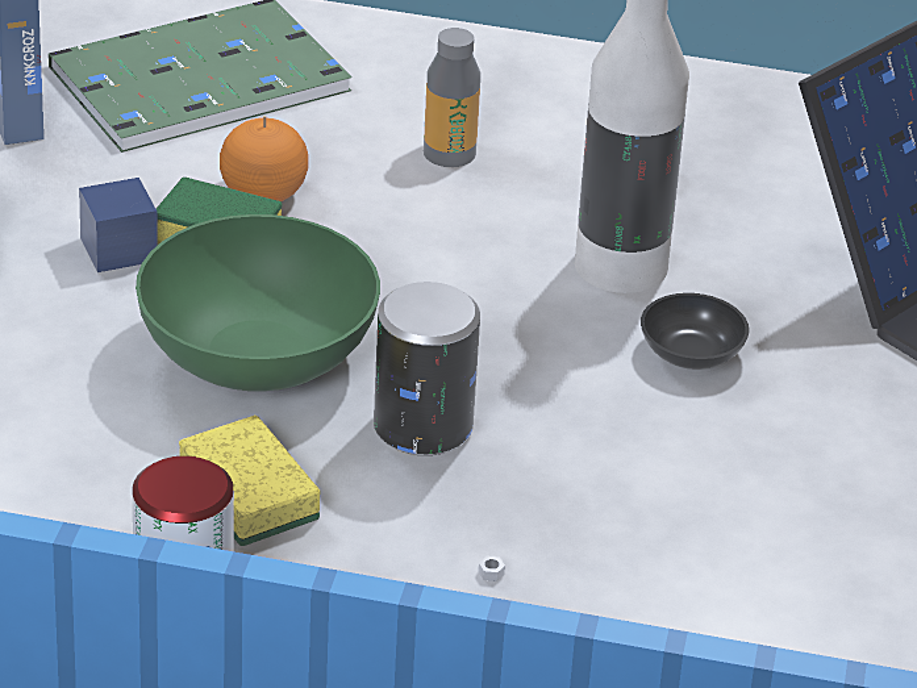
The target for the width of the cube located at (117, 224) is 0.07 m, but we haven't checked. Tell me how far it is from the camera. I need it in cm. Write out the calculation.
True size ≈ 6.1 cm
Endpoints: (80, 231), (156, 218)
Size in the image = √((156 - 80)² + (231 - 218)²) = 77 px
Focal length ≈ 2840 px
Distance = focal length × true size / size in the image = 2840 × 6.1 / 77 = 225.0 cm
